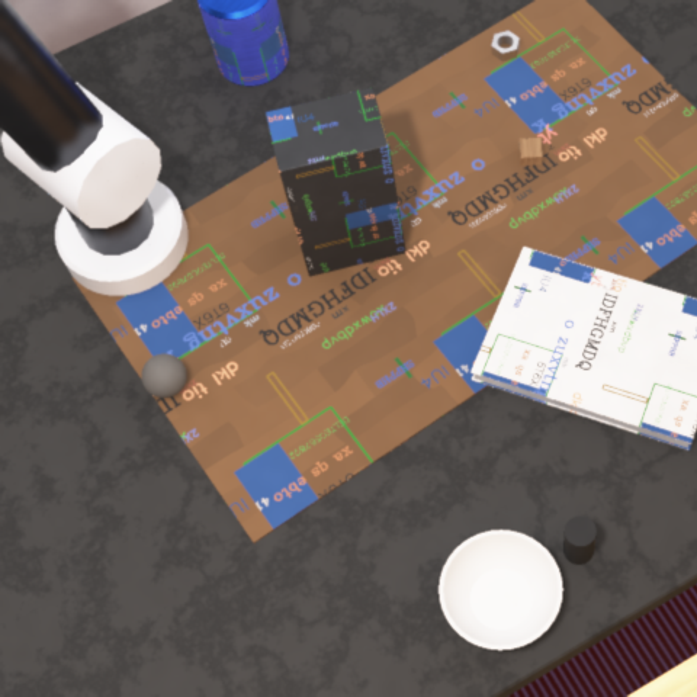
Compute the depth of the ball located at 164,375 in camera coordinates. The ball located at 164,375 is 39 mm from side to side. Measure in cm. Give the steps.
Real size ≈ 3.9 cm (from the question)
Edges: (141, 376), (186, 376)
Size in pixels = 186 - 141 = 45 px
Focal length ≈ 1380 px
Distance from the camera = focal length × real size / size in pixels = 1380 × 3.9 / 45 = 119.6 cm
